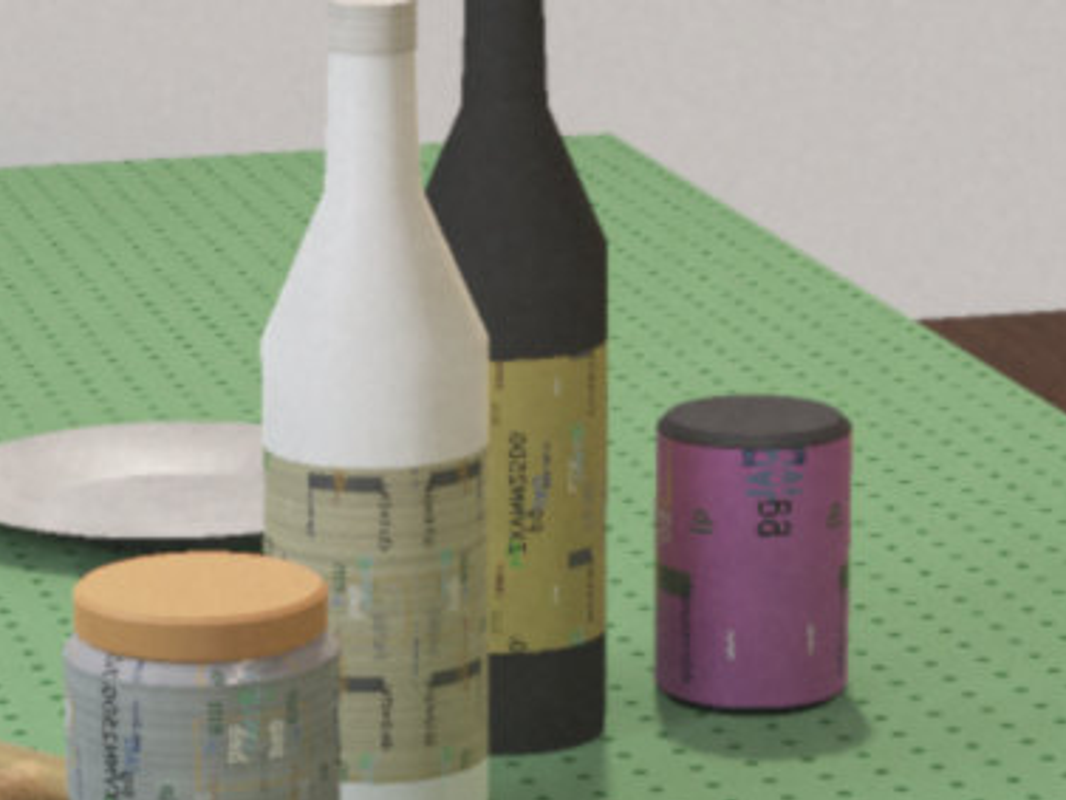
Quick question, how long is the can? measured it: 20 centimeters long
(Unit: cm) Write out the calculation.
Physical span = 20.0 cm (given)
So the length is 20.0 cm.
